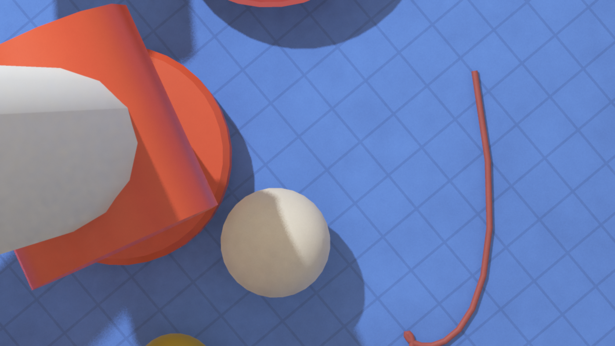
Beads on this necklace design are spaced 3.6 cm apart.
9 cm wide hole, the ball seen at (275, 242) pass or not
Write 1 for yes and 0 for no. 1
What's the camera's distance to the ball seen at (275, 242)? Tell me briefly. The ball seen at (275, 242) has a depth from the camera of 90.1 cm.
